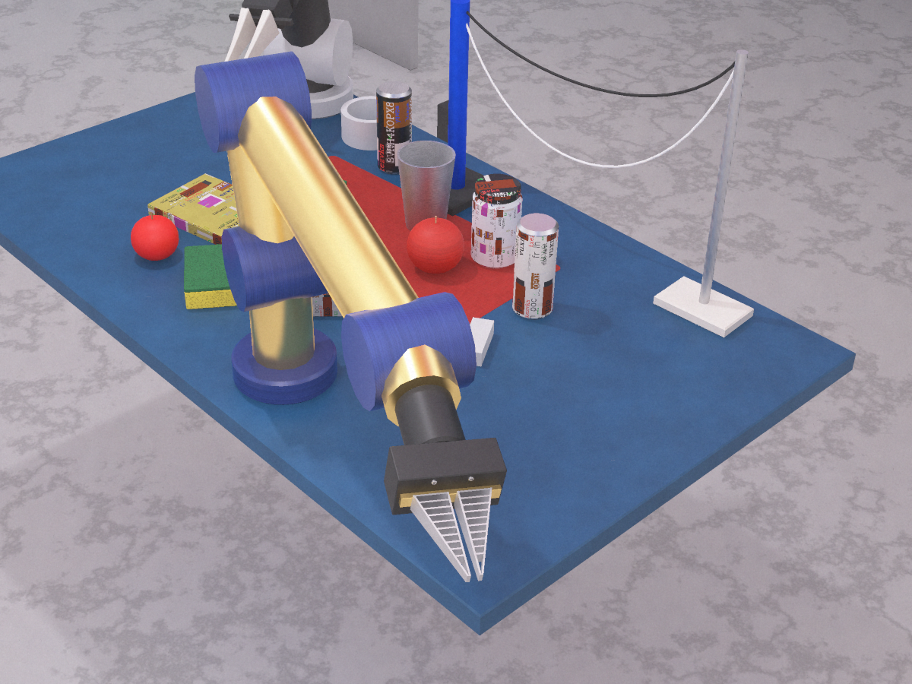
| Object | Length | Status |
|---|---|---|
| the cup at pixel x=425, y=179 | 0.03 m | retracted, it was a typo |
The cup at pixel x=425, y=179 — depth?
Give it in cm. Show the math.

True size ≈ 11.3 cm
Endpoints: (424, 140), (434, 217)
Size in the image = √((434 - 424)² + (217 - 140)²) = 78 px
Focal length ≈ 1340 px
Depth = focal length × true size / size in the image = 1340 × 11.3 / 78 = 194.1 cm
